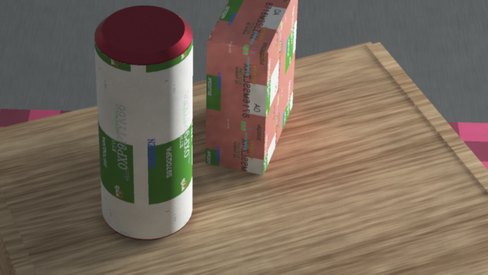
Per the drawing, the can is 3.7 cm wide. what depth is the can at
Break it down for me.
Actual span ~ 3.7 cm (your figure)
Edge pixels: (98, 122), (192, 122)
Apparent span = 192 - 98 = 94 px
Focal length ~ 1490 px
Distance from the camera = focal length * actual span / apparent span = 1490 * 3.7 / 94 = 58.6 cm
